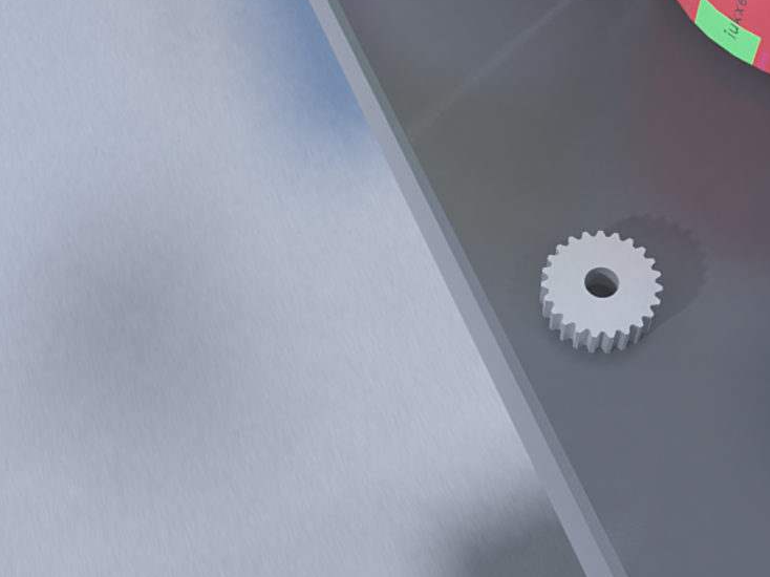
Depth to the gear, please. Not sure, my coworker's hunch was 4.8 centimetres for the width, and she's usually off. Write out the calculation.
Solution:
True size ≈ 2.3 cm
Edge pixels: (542, 284), (659, 299)
Size in the image = √((659 − 542)² + (299 − 284)²) = 118 px
Focal length ≈ 950 px
Distance from the camera = focal length × true size / size in the image = 950 × 2.3 / 118 = 18.5 cm
